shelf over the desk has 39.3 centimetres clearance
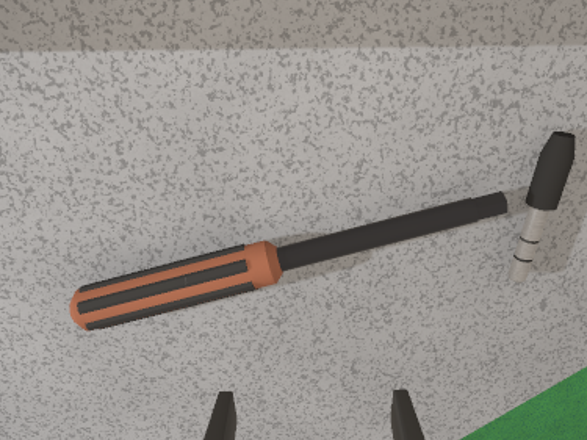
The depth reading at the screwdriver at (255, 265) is 15.6 centimetres.
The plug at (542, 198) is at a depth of 15.7 centimetres.
